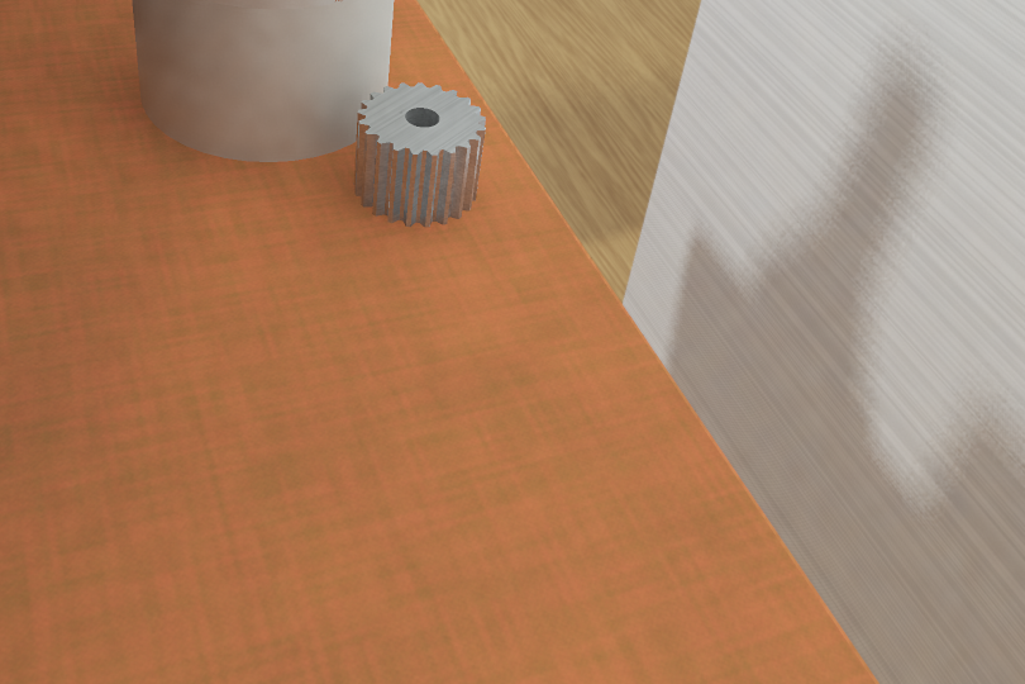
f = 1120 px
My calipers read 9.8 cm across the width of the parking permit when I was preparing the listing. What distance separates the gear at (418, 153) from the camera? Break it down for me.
True span ≈ 2.8 cm
Endpoints: (356, 150), (481, 159)
Span in pixels = sqrt((481 - 356)^2 + (159 - 150)^2) = 125 px
Distance from the camera = focal length * true span / span in pixels = 1120 * 2.8 / 125 = 25.1 cm
